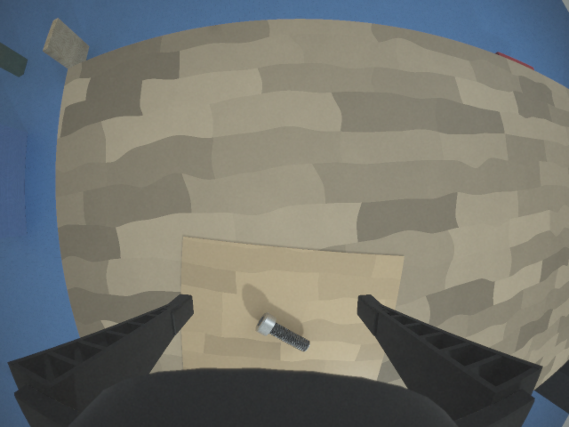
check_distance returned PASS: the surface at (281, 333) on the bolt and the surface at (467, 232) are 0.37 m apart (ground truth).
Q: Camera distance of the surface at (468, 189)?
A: approx. 0.391 m
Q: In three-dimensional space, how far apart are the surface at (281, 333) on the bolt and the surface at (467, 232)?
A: 0.37 m
